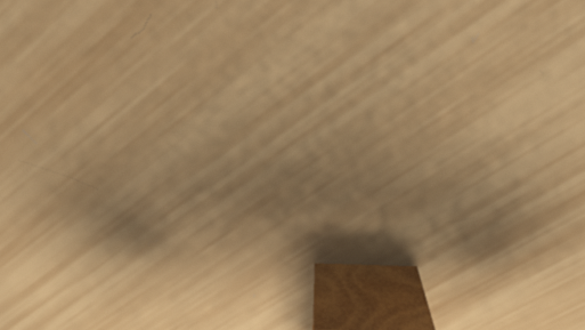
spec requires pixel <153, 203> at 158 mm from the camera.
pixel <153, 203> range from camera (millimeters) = 175
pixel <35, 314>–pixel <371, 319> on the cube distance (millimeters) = 128
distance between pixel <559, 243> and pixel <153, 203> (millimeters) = 136
